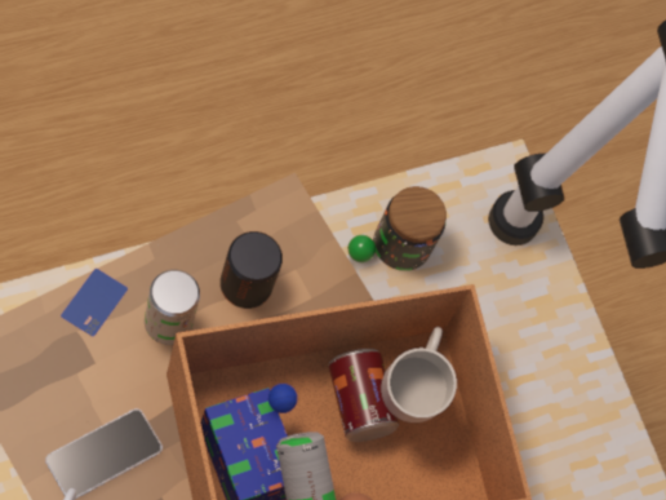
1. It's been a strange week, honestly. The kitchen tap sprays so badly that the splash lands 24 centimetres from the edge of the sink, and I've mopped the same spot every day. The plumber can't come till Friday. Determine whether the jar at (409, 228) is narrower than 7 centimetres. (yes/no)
No
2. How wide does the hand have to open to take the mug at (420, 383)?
10 centimetres
